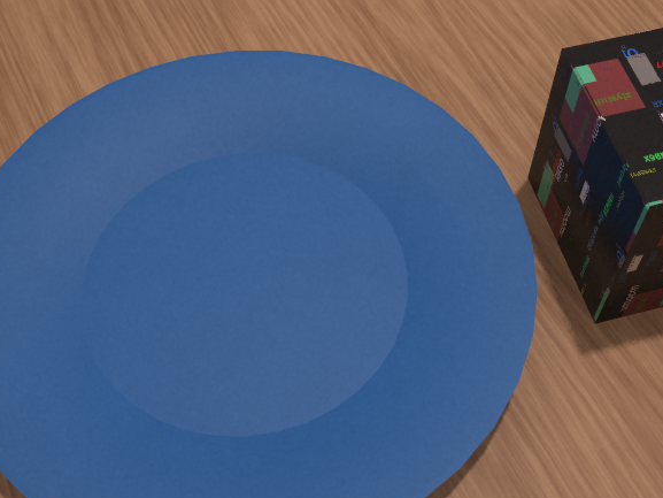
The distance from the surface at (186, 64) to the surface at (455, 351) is 169 millimeters.
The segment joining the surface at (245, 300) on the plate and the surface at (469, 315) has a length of 83 millimeters.
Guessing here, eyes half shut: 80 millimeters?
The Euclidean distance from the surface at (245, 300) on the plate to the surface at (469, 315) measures 83 millimeters.
